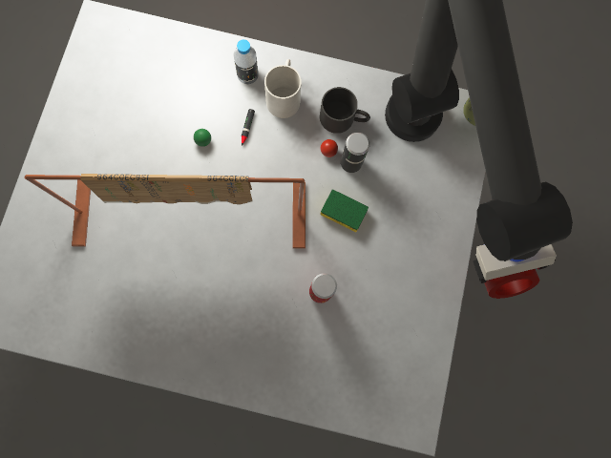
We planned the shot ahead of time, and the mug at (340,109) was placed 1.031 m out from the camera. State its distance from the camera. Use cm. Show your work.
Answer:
Distance ≈ 103.1 cm (from the question)
So the depth is 103.1 cm.
